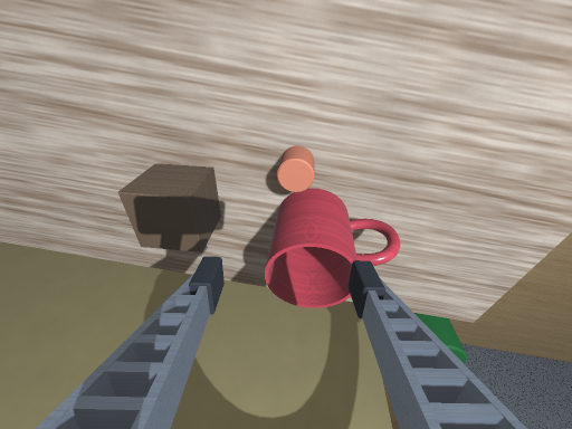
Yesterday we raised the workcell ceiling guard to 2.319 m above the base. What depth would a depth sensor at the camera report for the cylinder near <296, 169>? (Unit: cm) roughly 19.2 cm
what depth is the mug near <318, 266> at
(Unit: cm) roughly 24.7 cm
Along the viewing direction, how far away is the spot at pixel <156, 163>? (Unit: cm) roughly 23.4 cm
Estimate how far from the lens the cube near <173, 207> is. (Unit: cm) roughly 19.1 cm
